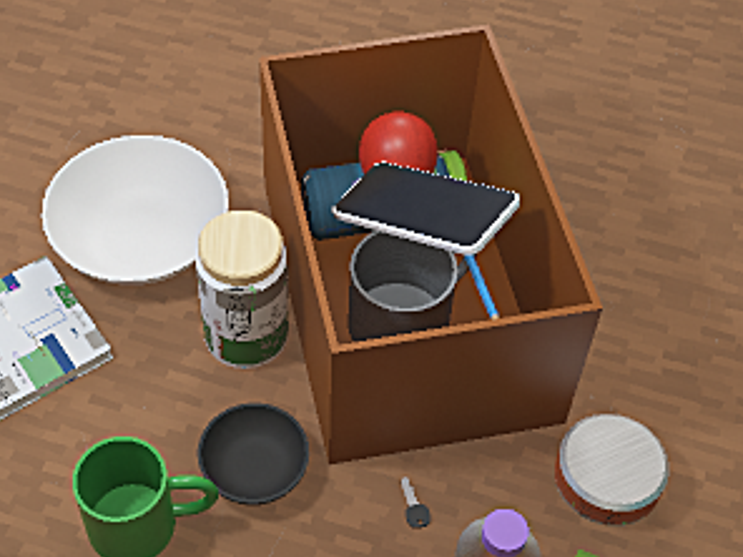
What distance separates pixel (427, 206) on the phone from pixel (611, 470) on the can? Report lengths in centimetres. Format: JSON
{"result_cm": 25}

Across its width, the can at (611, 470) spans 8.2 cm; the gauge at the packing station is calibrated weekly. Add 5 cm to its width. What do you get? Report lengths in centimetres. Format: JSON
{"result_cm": 13.2}

